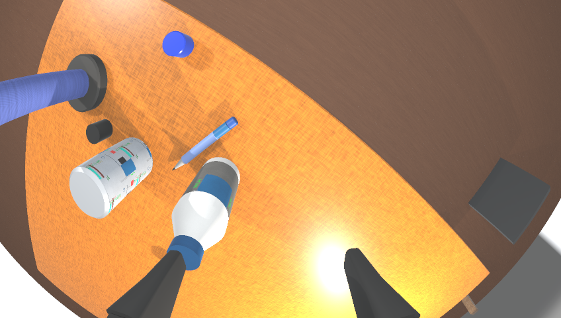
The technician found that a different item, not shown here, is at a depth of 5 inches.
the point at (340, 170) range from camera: 13 inches.
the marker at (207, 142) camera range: 11 inches.
